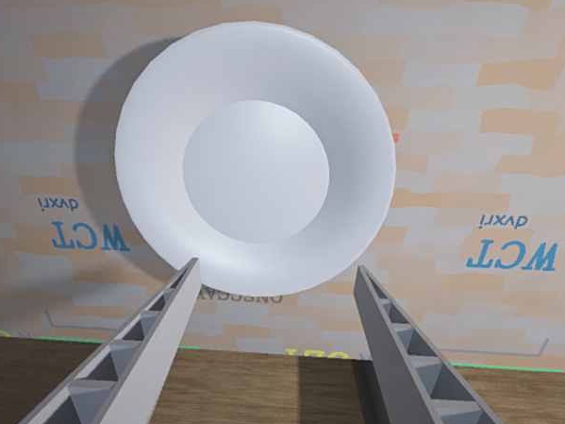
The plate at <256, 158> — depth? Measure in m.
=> 0.193
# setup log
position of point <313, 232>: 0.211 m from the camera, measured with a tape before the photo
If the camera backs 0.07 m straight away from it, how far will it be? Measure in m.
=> 0.281
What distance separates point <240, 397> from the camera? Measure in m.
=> 0.559
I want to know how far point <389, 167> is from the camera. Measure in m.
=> 0.178
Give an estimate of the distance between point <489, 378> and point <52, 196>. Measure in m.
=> 0.841
